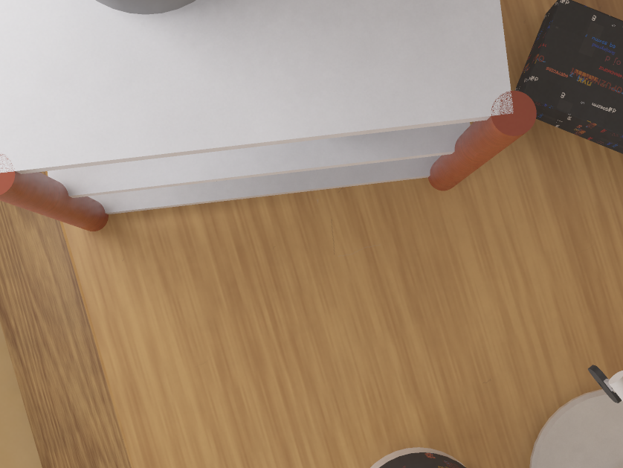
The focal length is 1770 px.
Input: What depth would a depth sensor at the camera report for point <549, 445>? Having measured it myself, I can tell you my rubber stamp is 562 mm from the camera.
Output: Close to 1145 mm.
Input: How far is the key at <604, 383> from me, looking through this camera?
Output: 845 mm from the camera.
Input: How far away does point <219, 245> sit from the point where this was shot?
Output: The camera is 1162 mm from point <219, 245>.
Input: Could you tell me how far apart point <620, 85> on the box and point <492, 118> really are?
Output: About 337 mm apart.
